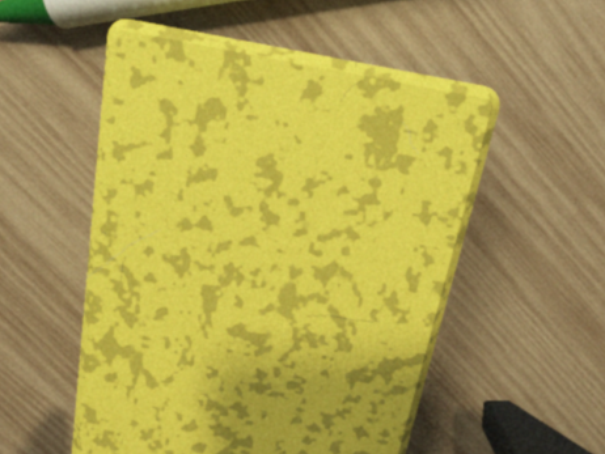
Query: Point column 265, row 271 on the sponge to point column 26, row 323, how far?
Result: 85 mm
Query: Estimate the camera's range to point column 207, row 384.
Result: 103 mm
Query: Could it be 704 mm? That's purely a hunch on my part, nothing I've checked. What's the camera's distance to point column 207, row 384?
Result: 103 mm
